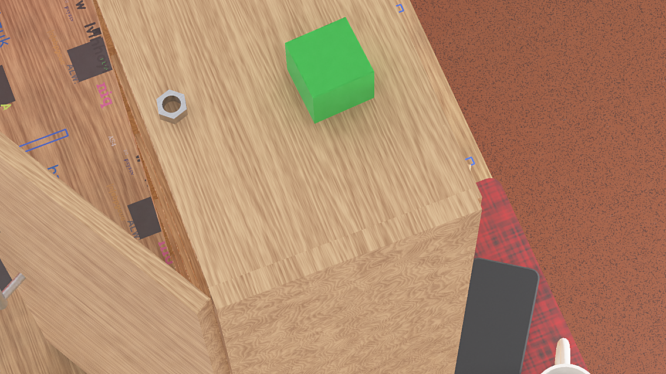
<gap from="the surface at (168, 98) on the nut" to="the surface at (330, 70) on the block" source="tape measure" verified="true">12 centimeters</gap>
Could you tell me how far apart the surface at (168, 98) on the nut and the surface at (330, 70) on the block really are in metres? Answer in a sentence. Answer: The segment joining the surface at (168, 98) on the nut and the surface at (330, 70) on the block has a length of 0.12 meters.
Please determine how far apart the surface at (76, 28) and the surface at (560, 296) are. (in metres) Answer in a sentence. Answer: Going straight from the surface at (76, 28) to the surface at (560, 296) covers 1.08 meters.
